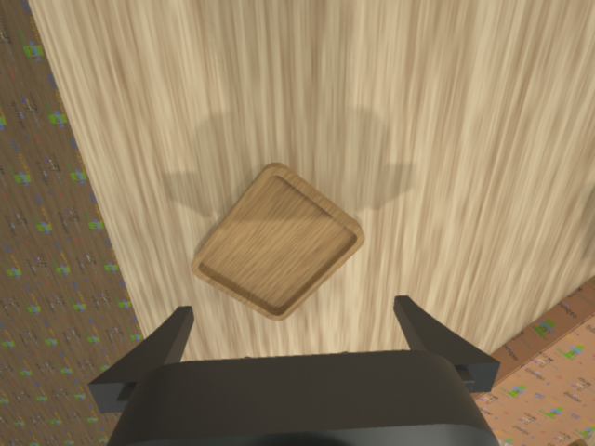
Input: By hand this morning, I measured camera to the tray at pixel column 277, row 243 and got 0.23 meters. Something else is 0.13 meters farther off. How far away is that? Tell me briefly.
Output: That would be 0.36 meters.
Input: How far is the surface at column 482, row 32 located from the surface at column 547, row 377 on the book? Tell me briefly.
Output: It comes to 0.293 meters.
